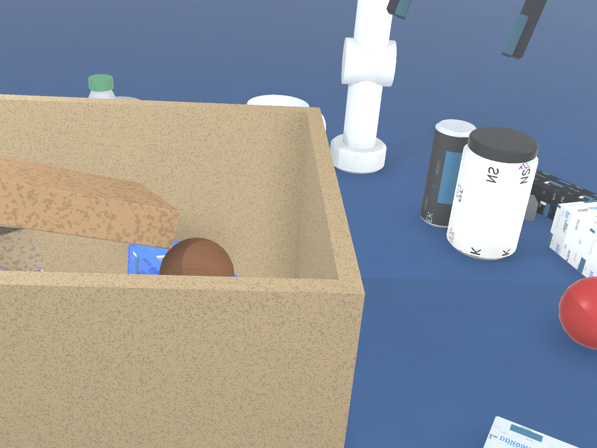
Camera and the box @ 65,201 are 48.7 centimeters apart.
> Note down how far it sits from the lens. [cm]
48.7
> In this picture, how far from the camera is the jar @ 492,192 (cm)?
83.7
